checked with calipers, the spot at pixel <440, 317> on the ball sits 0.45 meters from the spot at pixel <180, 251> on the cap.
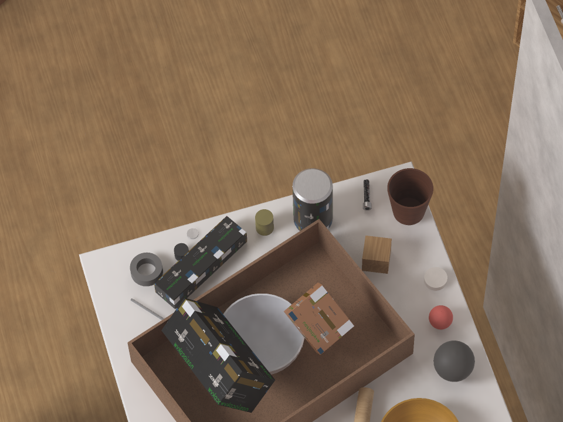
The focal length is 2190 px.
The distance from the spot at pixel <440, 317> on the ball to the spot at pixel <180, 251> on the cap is 0.45 meters.
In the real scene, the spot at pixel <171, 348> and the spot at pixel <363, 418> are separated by 0.34 meters, point to point.
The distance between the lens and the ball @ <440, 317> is 3.57 meters.
